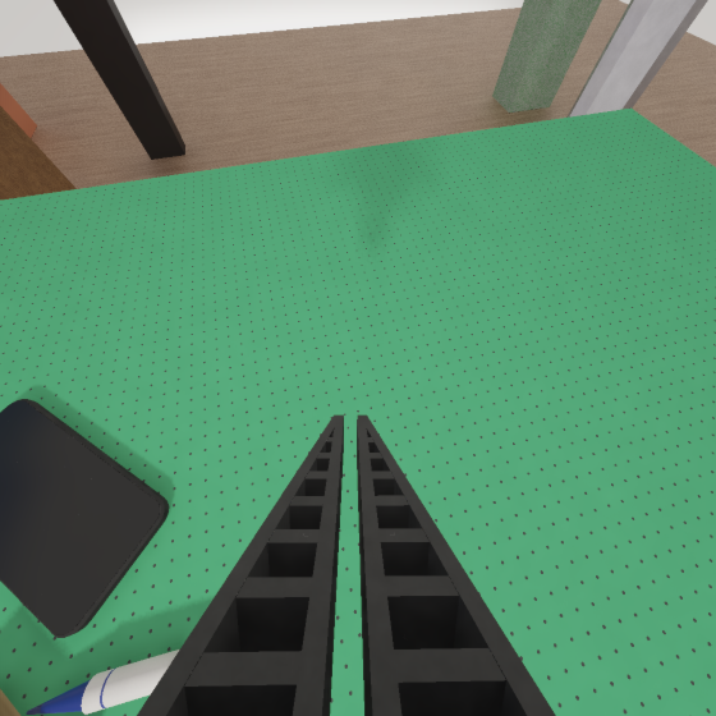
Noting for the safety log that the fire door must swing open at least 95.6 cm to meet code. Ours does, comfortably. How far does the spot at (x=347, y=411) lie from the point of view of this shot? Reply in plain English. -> The range from the camera to the spot at (x=347, y=411) is 21.7 cm.
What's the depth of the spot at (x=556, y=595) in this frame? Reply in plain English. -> The camera sees the spot at (x=556, y=595) at a depth of 16.6 cm.
